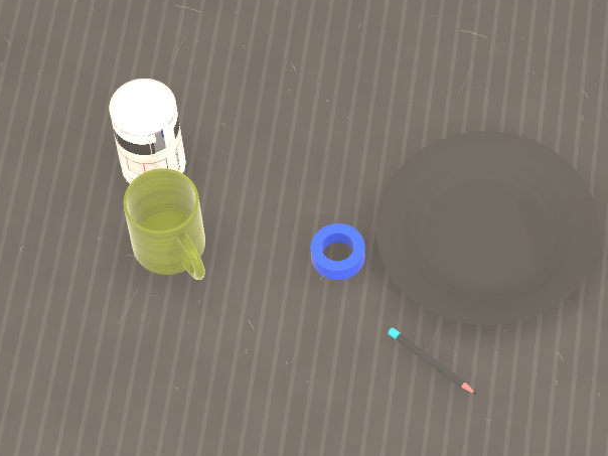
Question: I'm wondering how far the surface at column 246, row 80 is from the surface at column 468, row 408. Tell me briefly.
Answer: 0.44 m

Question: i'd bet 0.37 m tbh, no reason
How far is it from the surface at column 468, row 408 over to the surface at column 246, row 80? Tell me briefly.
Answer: Looks like 0.44 m.

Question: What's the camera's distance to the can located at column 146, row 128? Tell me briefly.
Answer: The can located at column 146, row 128 sits about 2.43 m away.

